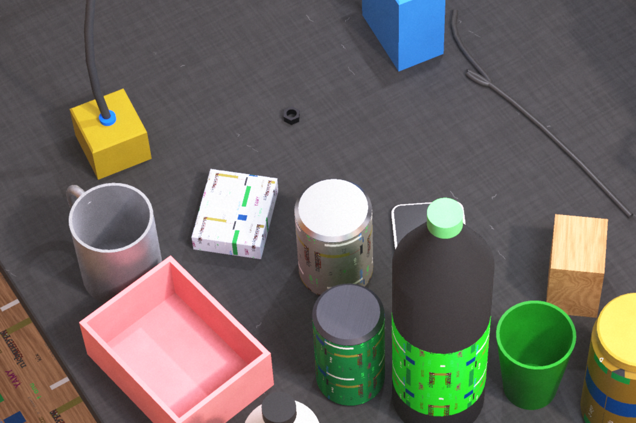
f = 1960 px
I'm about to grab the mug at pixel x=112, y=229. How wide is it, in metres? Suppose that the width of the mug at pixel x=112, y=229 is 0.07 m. 0.07 m.
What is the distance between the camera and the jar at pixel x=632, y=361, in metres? 1.53 m.
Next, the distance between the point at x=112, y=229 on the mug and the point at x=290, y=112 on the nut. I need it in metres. 0.21 m.
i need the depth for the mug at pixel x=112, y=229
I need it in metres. 1.74 m.
